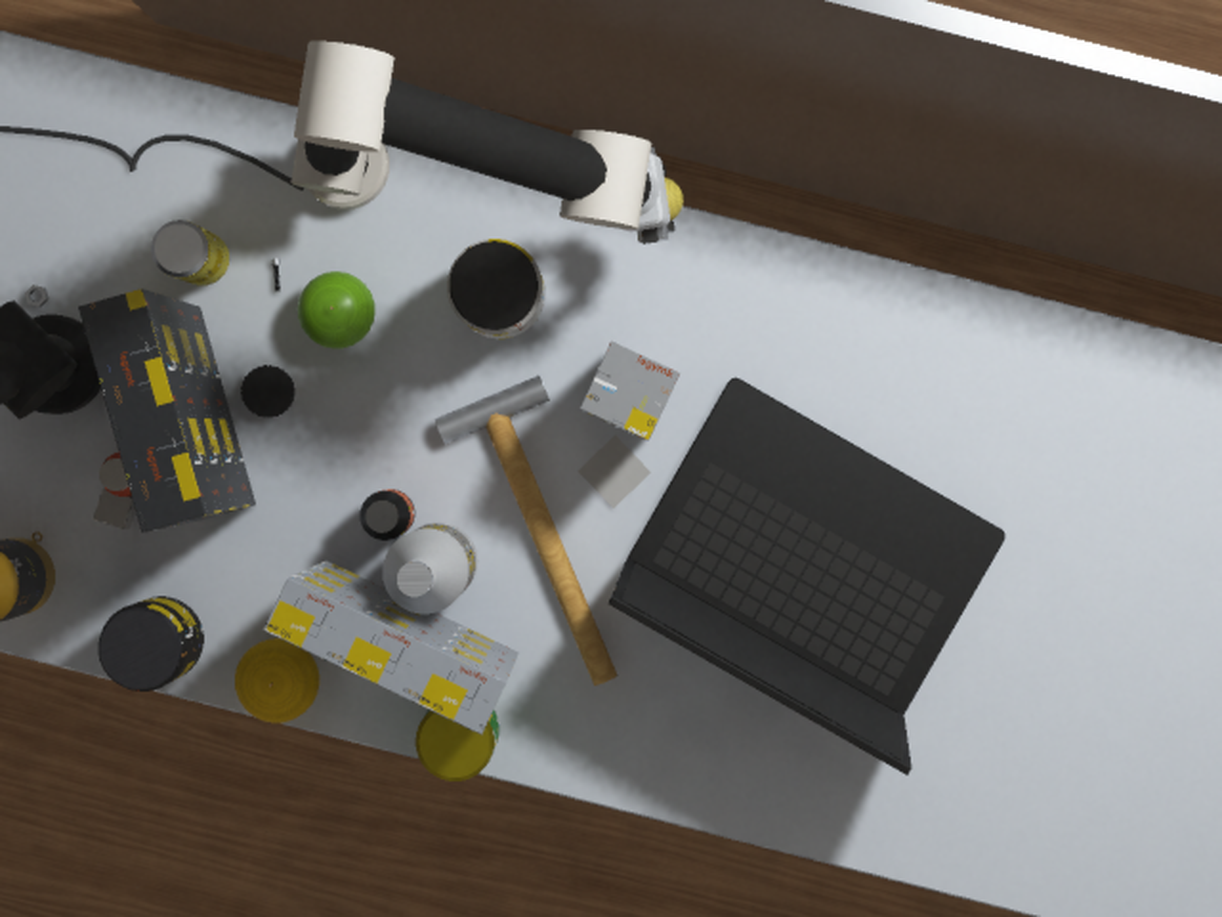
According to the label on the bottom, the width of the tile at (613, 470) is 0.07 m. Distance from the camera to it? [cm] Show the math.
True size = 7.0 cm (as stated)
Edges: (596, 490), (633, 453)
Apparent size = √((633 - 596)² + (490 - 453)²) = 52 px
Focal length ≈ 2460 px
Distance from the camera = focal length × true size / apparent size = 2460 × 7.0 / 52 = 331.2 cm
